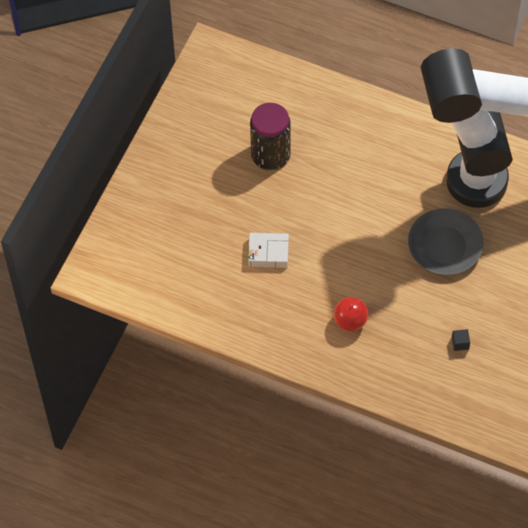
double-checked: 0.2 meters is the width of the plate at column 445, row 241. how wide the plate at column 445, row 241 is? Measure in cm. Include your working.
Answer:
Physical size ≈ 20.0 cm (given)
Answer: 20.0 cm
